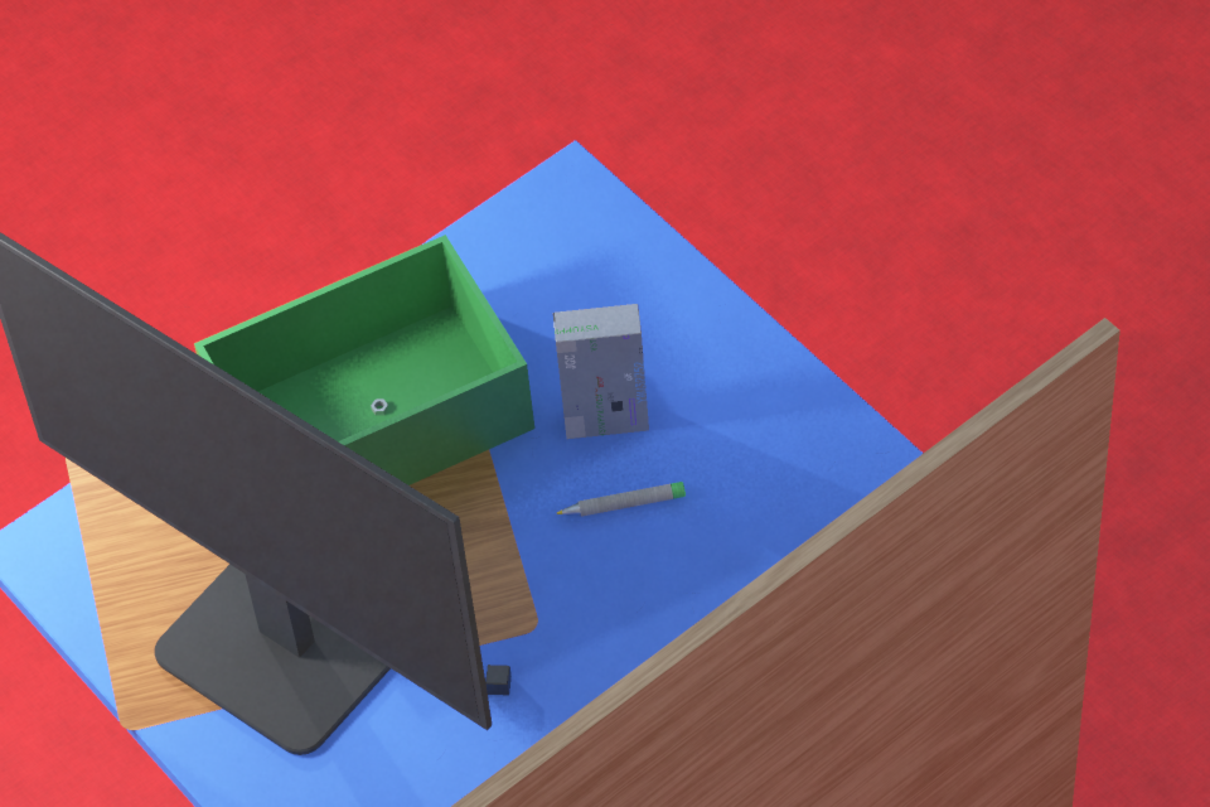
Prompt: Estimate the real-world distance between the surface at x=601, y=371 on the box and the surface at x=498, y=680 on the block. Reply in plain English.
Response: The direct distance between the surface at x=601, y=371 on the box and the surface at x=498, y=680 on the block works out to 0.35 metres.

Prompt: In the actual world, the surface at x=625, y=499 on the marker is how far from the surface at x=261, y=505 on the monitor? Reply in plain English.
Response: The 3D distance between the surface at x=625, y=499 on the marker and the surface at x=261, y=505 on the monitor comes to 0.5 metres.

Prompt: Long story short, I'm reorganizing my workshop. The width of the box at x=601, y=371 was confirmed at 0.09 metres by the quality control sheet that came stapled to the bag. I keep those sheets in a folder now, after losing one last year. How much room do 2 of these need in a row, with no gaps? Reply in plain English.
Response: Going by the figure you gave, it's 0.18 metres.

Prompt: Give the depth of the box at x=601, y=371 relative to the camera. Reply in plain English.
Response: The z-distance from the camera to the box at x=601, y=371 is 3.94 metres.

